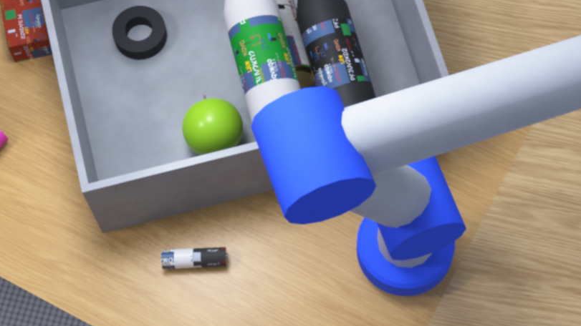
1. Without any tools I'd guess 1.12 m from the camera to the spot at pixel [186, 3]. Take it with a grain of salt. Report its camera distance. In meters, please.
1.48
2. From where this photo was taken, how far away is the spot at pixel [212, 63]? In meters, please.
1.45
